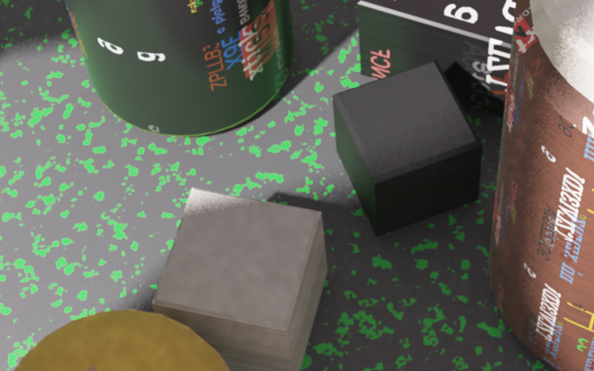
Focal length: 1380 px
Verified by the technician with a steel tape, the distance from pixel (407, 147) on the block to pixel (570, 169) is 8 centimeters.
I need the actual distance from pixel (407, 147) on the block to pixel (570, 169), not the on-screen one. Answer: 8 centimeters
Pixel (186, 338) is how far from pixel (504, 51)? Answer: Roughly 11 centimeters
